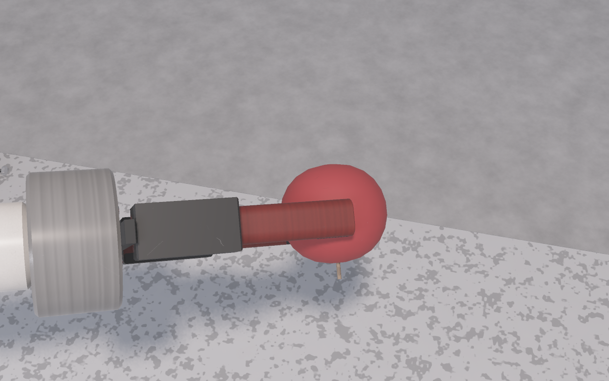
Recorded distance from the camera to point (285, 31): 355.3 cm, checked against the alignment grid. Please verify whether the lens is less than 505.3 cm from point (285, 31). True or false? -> True.
